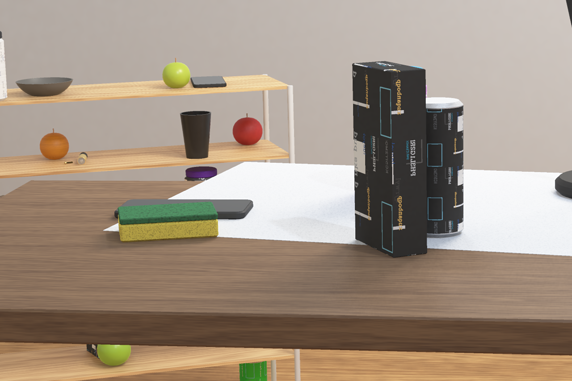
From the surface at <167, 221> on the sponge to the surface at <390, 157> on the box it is 0.25 m.
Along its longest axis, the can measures 0.14 m.
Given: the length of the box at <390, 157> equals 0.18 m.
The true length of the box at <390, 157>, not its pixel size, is 0.18 m.
